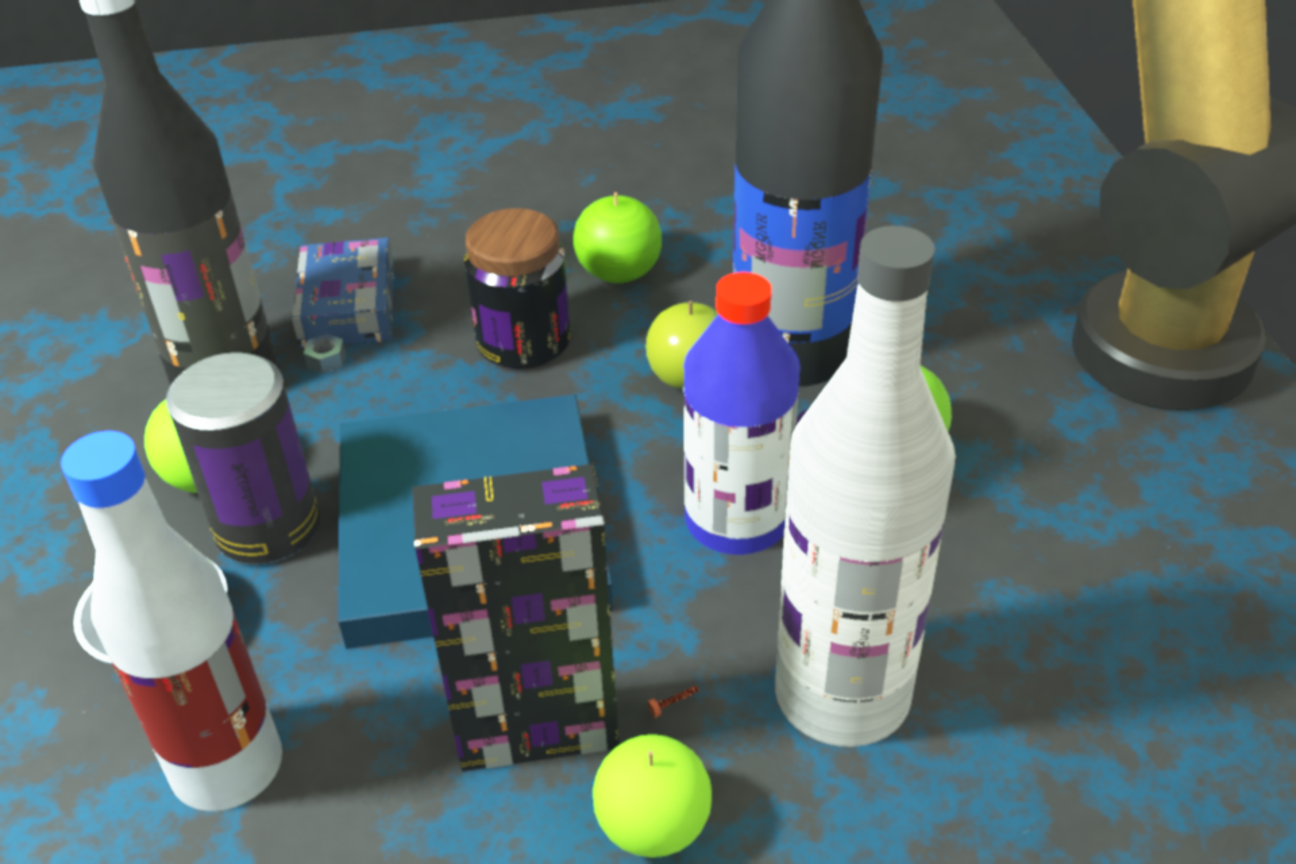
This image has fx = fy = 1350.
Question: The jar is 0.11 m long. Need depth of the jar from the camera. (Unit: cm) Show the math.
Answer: Physical size = 11.0 cm (given)
Edge pixels: (509, 210), (525, 367)
Size in pixels = √((525 - 509)² + (367 - 210)²) = 158 px
Distance from the camera = focal length × physical size / size in pixels = 1350 × 11.0 / 158 = 94.0 cm
